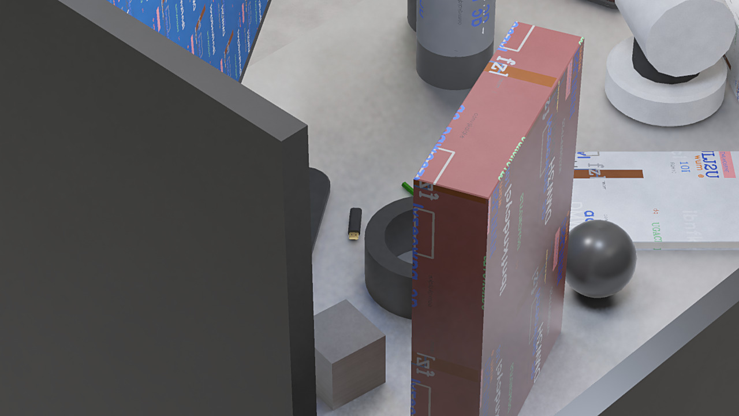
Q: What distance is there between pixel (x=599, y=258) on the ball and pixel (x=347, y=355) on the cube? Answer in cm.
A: Measured in 3D, the distance from pixel (x=599, y=258) on the ball to pixel (x=347, y=355) on the cube is 23.8 centimeters.
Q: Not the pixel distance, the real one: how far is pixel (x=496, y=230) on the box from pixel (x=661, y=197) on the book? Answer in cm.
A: As the crow flies, pixel (x=496, y=230) on the box to pixel (x=661, y=197) on the book is 45 centimeters.
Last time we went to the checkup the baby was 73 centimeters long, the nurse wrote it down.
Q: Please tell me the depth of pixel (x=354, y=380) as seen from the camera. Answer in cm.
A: The camera is separated from pixel (x=354, y=380) by 162.1 centimeters.
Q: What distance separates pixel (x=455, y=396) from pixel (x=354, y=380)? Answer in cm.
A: A straight line from pixel (x=455, y=396) to pixel (x=354, y=380) would be 15.1 centimeters long.
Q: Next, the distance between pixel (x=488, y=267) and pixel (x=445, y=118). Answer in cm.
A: The distance from pixel (x=488, y=267) to pixel (x=445, y=118) is 52.9 centimeters.
